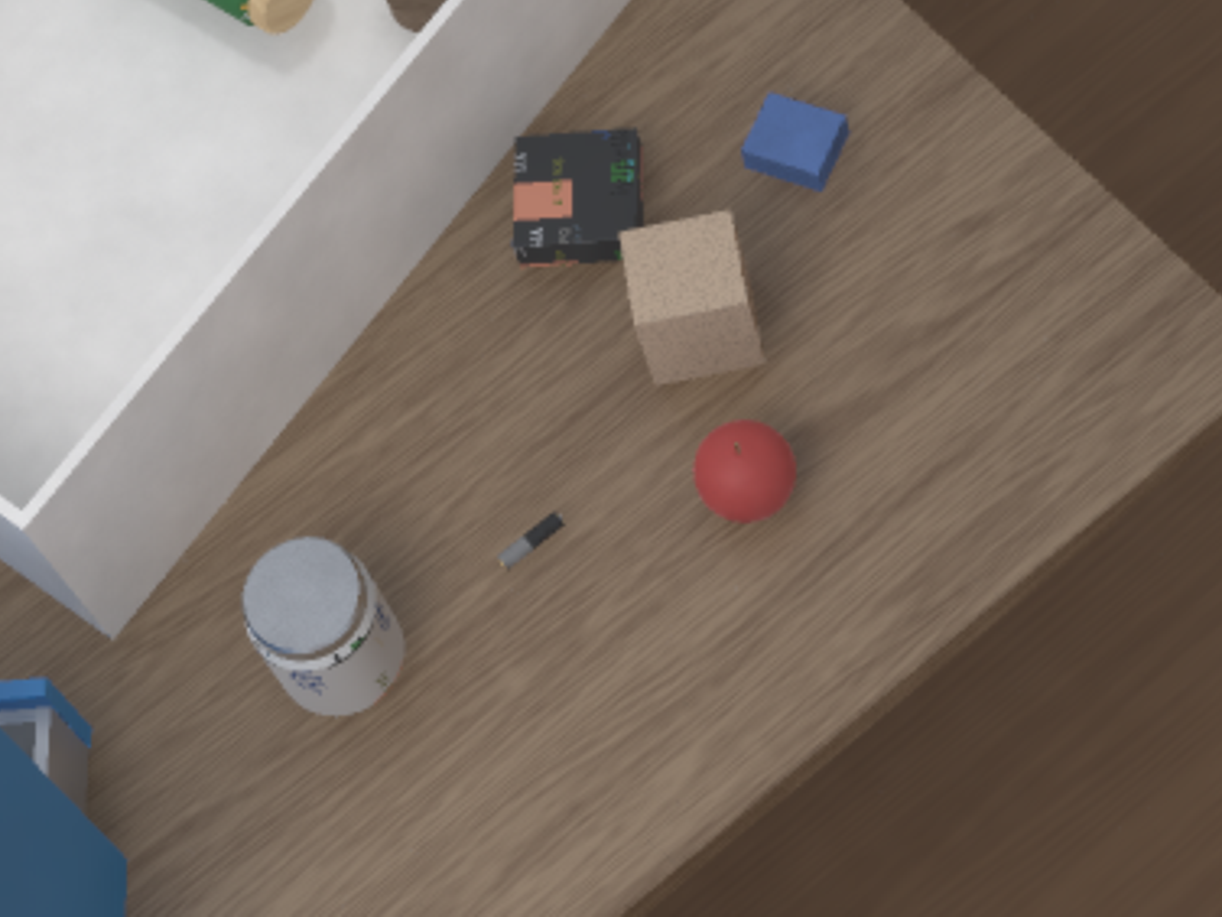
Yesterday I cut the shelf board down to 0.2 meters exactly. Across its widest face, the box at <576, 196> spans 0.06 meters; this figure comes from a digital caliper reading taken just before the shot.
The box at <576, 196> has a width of 0.06 meters.
